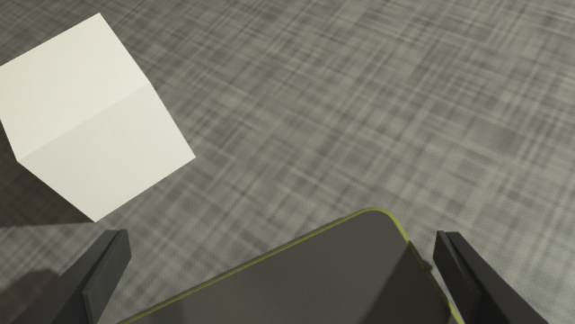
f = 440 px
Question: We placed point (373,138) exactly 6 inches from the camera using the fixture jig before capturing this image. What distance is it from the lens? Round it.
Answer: 6 inches

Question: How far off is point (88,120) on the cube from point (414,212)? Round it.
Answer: 4 inches

